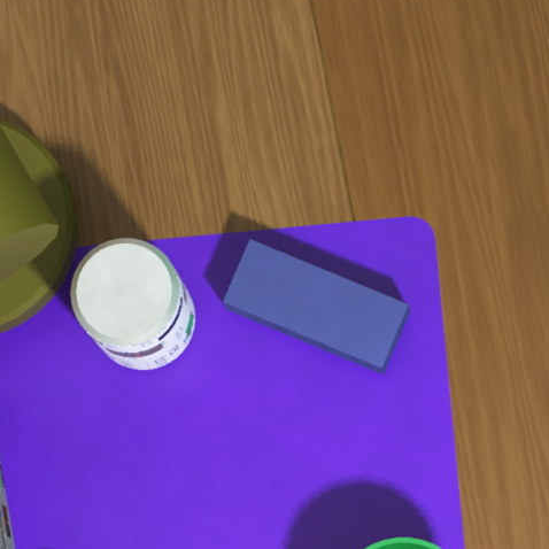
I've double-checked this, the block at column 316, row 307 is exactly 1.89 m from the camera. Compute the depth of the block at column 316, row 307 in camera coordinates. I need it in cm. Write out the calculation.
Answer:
Depth ≈ 189.0 cm (your figure)
There's nothing to calculate: the depth is 189.0 cm.
